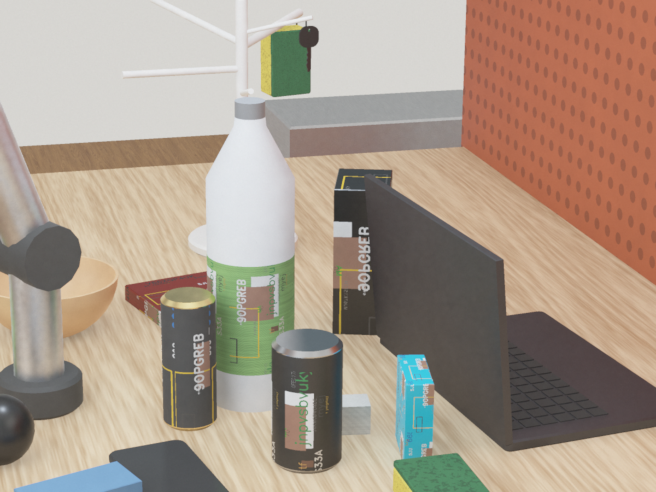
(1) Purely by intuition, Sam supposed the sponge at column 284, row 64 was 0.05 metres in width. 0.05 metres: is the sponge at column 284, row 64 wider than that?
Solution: yes
